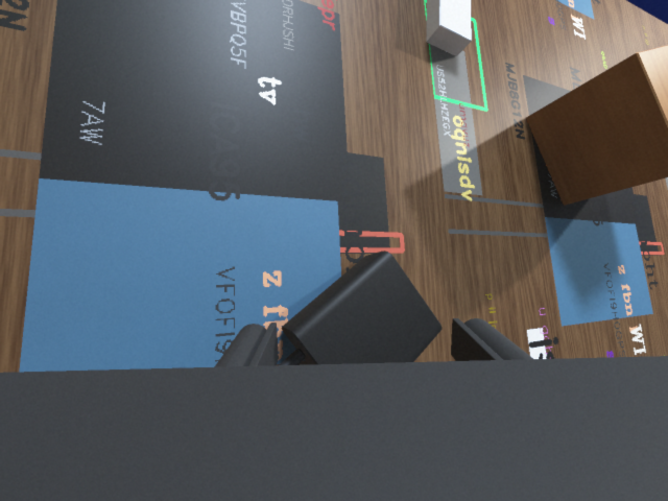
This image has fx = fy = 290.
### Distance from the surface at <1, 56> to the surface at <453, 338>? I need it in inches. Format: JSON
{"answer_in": 6.7}

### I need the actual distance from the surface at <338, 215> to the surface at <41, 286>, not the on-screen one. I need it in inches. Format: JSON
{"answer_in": 4}

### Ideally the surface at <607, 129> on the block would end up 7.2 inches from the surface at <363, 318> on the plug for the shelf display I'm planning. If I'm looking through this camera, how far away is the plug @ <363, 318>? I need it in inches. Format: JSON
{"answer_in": 4}

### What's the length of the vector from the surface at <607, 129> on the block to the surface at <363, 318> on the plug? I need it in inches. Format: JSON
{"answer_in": 6.7}

